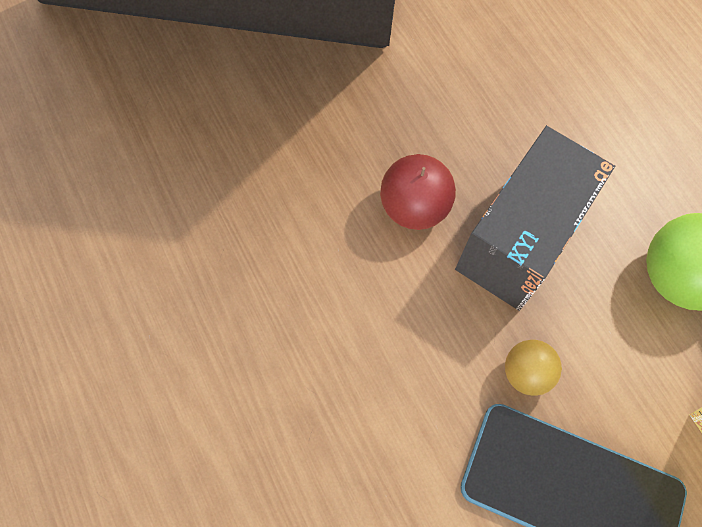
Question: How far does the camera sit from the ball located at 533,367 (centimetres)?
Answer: Approx. 51.1 cm.

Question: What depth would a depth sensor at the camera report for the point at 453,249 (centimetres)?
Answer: Approx. 59 cm.

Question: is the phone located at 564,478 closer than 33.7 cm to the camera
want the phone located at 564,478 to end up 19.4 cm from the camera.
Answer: Nope.

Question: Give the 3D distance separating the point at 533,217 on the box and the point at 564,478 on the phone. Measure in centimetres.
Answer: Approx. 19.6 cm.

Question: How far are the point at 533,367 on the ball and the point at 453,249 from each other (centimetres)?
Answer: Approx. 12.9 cm.

